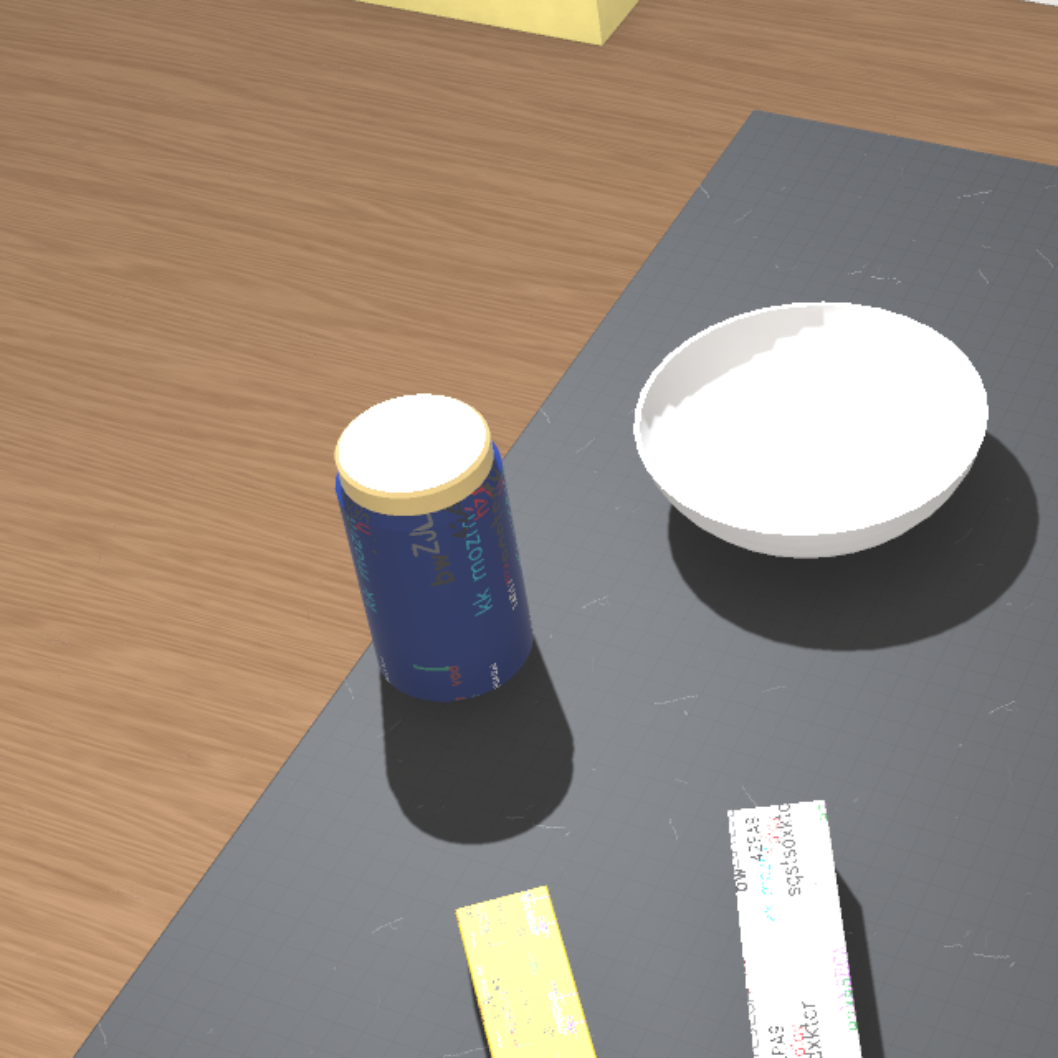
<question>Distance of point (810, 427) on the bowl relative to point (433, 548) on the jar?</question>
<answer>28.1 cm</answer>
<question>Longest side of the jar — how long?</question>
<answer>15.5 cm</answer>
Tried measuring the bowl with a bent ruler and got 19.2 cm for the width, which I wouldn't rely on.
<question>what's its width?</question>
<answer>18.4 cm</answer>
